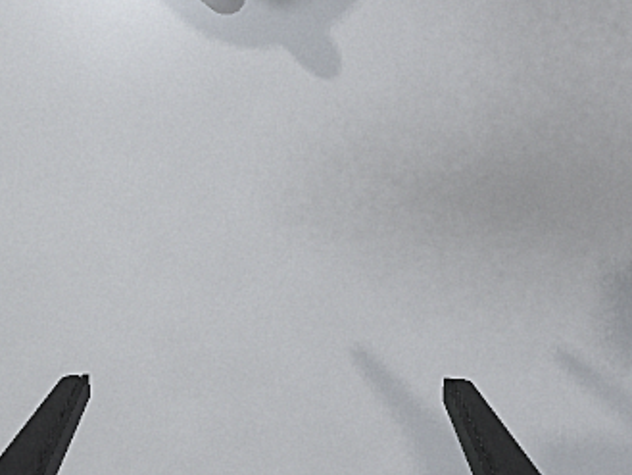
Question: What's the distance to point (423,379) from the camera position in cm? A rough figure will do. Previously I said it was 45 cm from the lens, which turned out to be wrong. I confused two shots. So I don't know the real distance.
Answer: 34 cm

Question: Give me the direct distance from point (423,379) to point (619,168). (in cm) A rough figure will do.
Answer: 12 cm

